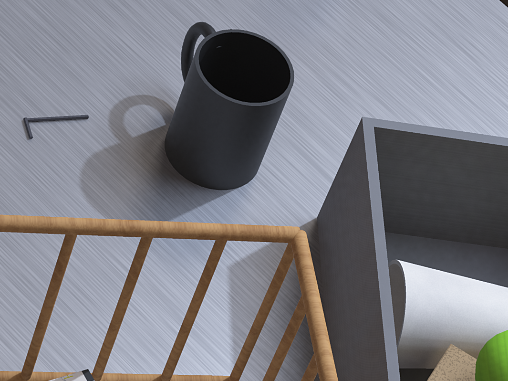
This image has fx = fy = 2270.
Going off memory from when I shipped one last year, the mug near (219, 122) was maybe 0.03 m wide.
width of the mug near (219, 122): 0.08 m
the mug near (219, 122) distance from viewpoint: 1.71 m
